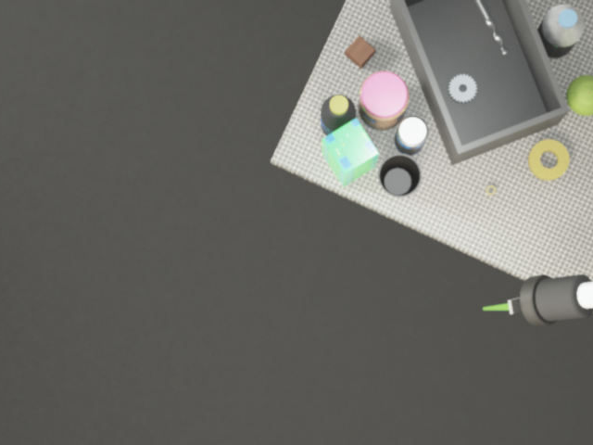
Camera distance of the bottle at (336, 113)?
about 3.35 m
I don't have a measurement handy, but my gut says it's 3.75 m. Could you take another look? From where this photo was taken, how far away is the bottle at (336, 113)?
about 3.35 m
